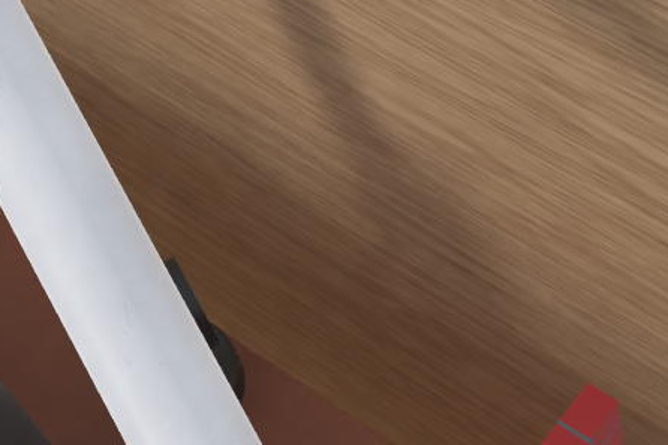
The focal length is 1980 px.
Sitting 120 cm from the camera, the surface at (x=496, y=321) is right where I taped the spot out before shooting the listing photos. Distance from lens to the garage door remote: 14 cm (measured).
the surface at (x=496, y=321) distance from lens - 120 cm.
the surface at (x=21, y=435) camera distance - 95 cm.
